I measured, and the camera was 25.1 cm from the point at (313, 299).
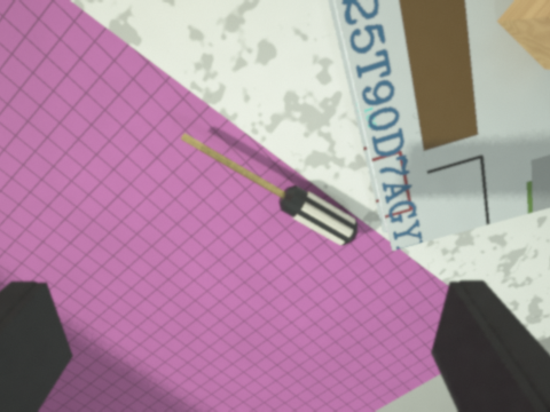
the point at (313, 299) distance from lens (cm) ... 25.1
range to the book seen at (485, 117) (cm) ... 17.3
